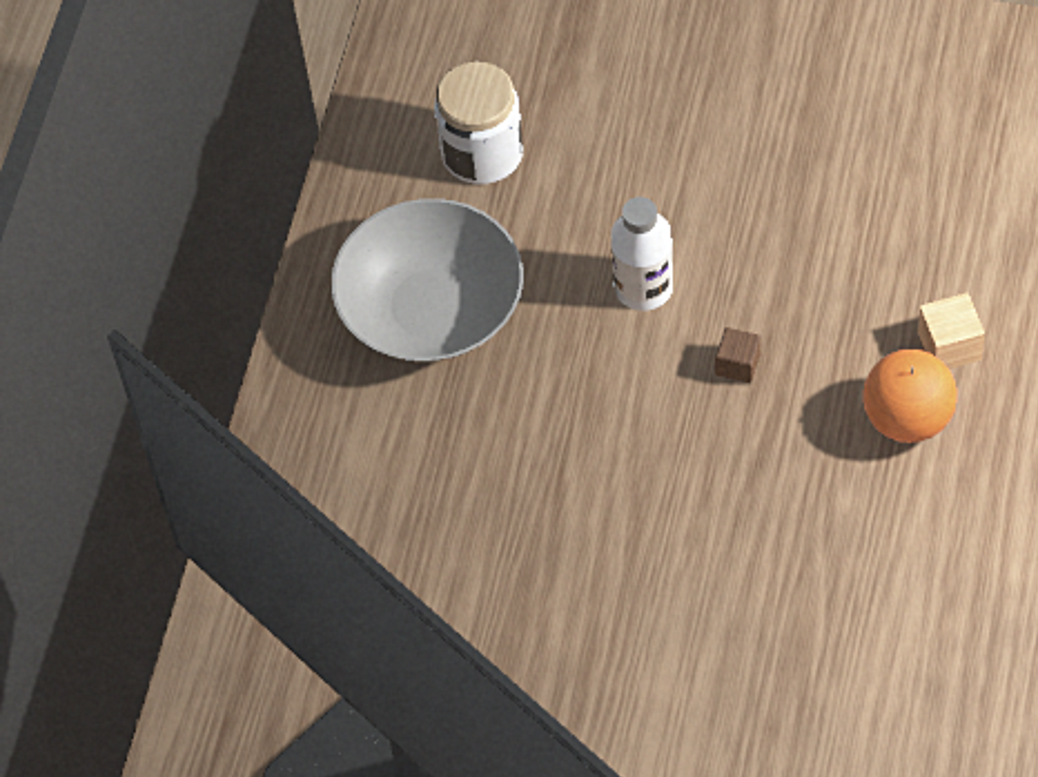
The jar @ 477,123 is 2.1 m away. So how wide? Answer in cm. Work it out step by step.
Distance from the camera ≈ 210.0 cm (from the question)
Edge pixels: (437, 127), (519, 118)
Apparent size = √((519 - 437)² + (127 - 118)²) = 82 px
Focal length ≈ 3270 px
True size = distance from the camera · apparent size / focal length = 210.0 · 82 / 3270 = 5.3 cm
